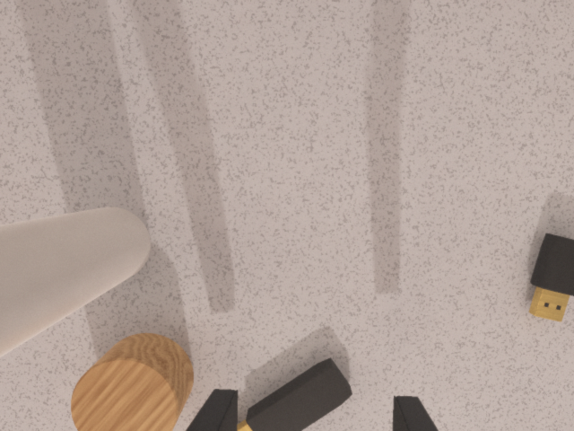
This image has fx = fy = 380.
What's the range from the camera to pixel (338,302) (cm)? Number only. 15.5
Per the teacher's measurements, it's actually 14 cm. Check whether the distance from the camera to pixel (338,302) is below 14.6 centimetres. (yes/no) Yes
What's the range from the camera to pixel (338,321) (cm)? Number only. 14.1
